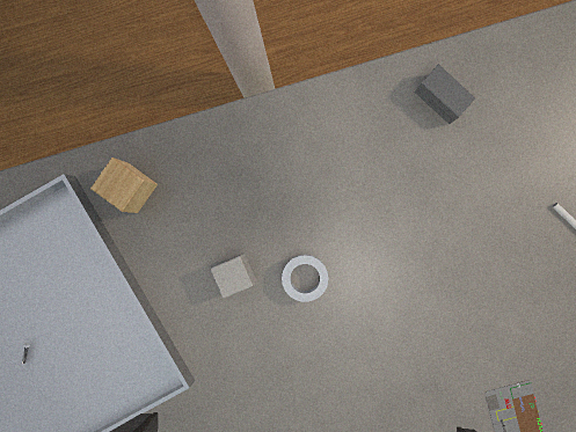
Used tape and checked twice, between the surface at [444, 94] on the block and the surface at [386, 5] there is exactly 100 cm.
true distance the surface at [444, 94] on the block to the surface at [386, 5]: 100 cm
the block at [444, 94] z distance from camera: 47 cm
